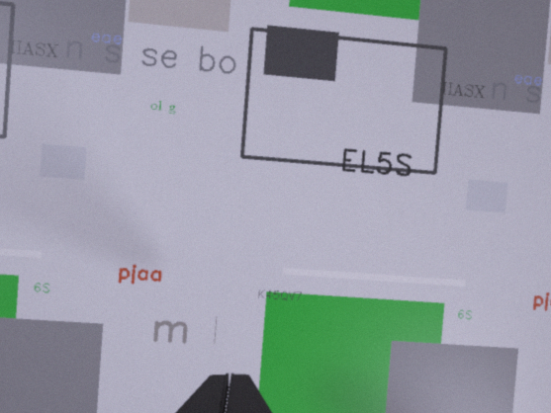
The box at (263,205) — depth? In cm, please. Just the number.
17.2
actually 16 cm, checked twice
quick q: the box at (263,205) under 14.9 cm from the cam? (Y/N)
N
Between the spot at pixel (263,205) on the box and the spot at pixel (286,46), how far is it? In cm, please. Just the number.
5.3
